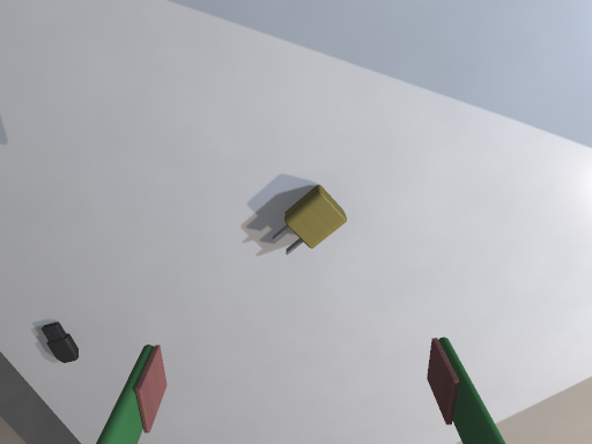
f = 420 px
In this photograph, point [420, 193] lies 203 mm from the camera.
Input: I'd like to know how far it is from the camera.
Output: 203 mm
